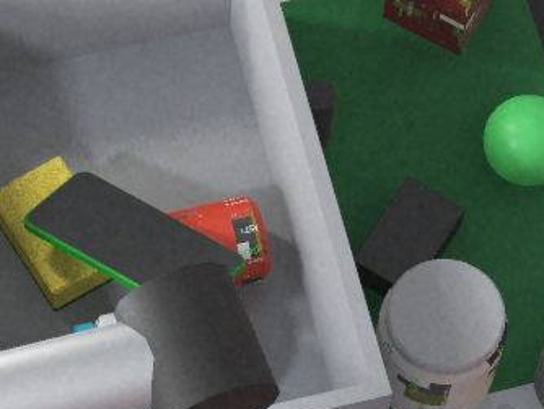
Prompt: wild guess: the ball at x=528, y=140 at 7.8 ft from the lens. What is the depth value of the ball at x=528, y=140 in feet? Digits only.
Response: 6.8

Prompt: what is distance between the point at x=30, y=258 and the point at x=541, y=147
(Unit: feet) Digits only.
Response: 1.2

